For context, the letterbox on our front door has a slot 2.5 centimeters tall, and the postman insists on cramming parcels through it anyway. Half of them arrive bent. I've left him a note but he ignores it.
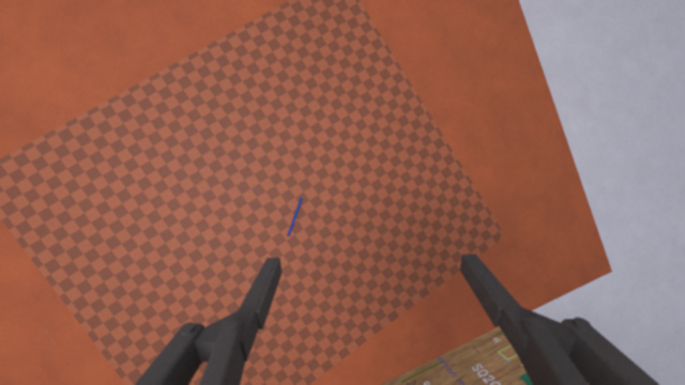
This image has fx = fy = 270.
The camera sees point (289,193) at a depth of 34 centimeters.
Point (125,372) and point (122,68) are 35 centimeters apart.
